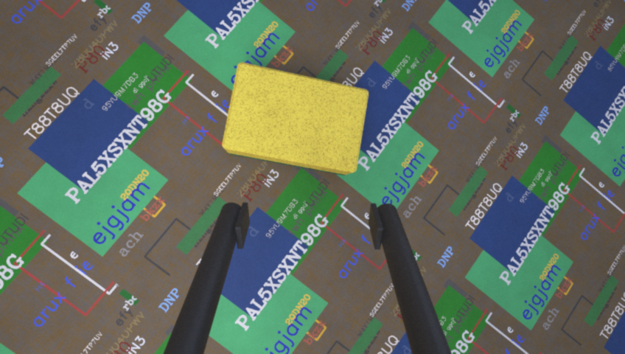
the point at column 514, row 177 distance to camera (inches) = 11
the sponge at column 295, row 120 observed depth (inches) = 9
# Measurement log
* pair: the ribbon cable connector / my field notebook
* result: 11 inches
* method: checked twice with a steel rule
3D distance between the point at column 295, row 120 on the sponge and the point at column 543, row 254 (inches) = 9
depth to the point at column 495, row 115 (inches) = 11
